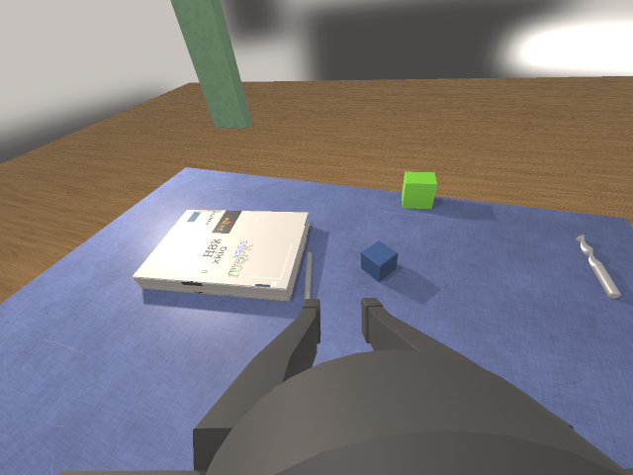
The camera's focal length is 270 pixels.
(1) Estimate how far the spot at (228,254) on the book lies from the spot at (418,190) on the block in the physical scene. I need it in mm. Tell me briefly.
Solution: Just about 288 millimetres.
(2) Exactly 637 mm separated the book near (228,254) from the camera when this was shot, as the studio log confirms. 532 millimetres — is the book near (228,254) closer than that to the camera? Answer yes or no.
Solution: no
